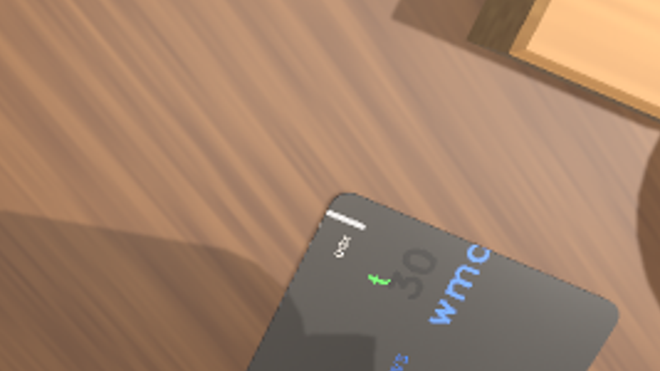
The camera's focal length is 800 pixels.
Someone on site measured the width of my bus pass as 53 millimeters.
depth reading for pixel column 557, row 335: 146 millimeters
